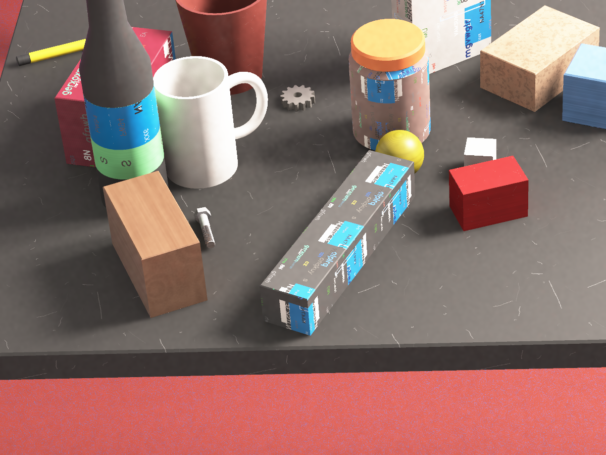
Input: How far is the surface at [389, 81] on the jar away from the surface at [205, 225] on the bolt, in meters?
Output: 0.2 m
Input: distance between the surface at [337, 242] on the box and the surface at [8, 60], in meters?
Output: 0.48 m
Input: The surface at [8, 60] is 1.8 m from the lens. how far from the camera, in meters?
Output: 1.8 m
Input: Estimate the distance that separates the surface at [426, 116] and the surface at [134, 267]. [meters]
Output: 0.31 m
